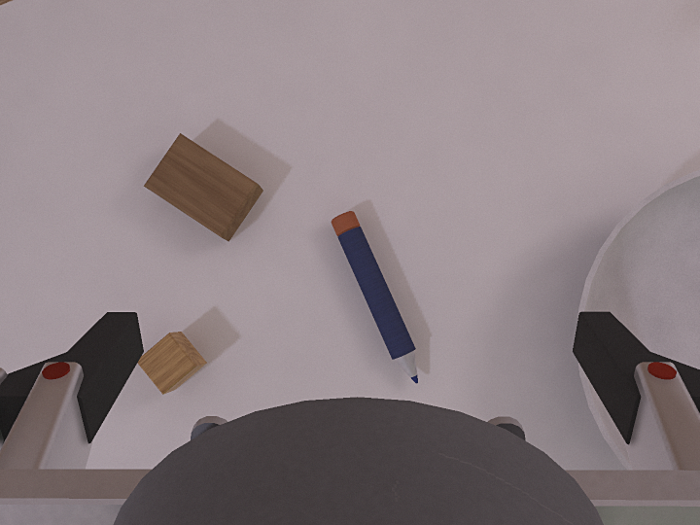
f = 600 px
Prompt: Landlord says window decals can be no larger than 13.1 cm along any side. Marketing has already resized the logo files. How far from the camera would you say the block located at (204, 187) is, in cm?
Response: Somewhere near 34.4 cm.

